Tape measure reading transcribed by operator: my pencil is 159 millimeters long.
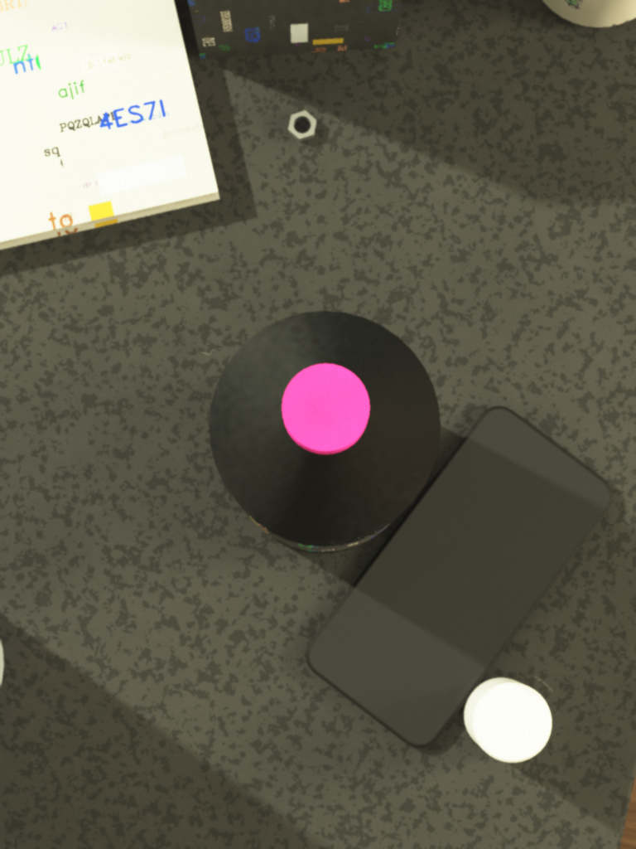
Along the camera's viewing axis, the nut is 1014 millimeters out.
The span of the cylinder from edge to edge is 35 millimeters.
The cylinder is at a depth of 936 millimeters.
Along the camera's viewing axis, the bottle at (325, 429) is 694 millimeters out.
